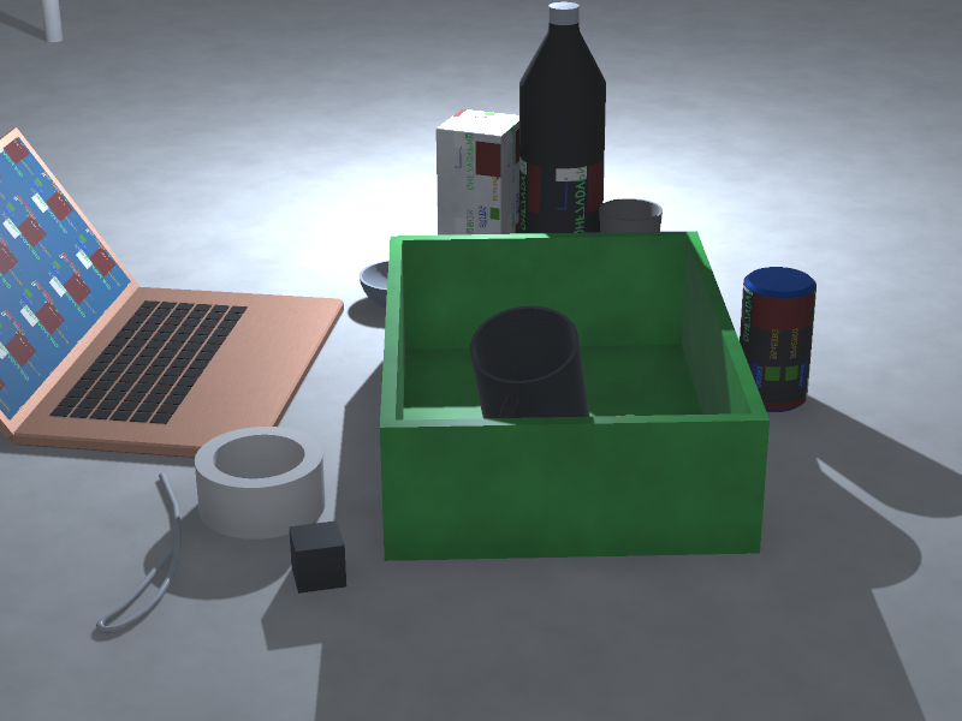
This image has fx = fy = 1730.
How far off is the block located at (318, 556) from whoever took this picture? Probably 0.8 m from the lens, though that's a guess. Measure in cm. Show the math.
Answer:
True size ≈ 4.0 cm
Edge pixels: (292, 560), (344, 553)
Apparent size = √((344 - 292)² + (560 - 553)²) = 52 px
Distance = focal length × true size / apparent size = 1730 × 4.0 / 52 = 133.1 cm
